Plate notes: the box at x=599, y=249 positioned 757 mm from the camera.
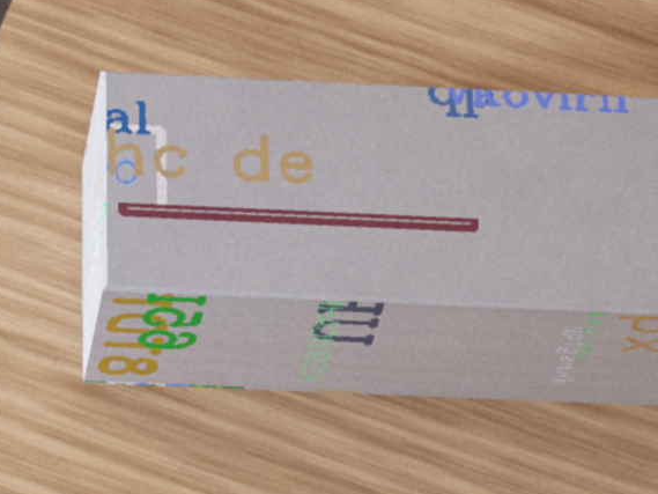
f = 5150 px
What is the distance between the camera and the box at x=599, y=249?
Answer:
757 mm.
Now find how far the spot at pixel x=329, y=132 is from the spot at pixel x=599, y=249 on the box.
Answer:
43 mm.
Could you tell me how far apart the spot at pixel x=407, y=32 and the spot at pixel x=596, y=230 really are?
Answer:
63 mm.
